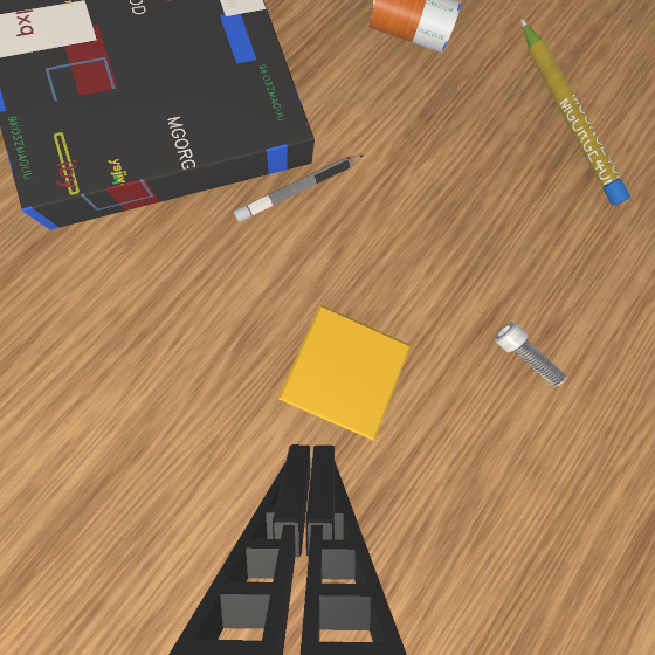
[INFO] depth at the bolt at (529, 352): 212 millimetres.
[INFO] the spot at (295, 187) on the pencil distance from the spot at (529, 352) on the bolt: 161 millimetres.
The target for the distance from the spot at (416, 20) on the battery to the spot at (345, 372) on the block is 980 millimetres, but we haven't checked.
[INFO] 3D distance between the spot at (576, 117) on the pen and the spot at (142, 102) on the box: 261 millimetres.
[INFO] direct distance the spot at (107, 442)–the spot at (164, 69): 196 millimetres.
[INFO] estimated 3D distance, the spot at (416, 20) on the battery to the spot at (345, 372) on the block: 219 millimetres.
